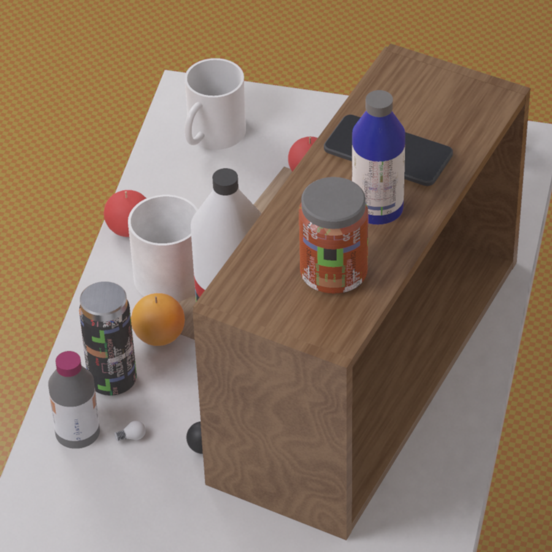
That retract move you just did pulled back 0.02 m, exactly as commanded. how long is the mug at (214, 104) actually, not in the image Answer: around 0.12 m
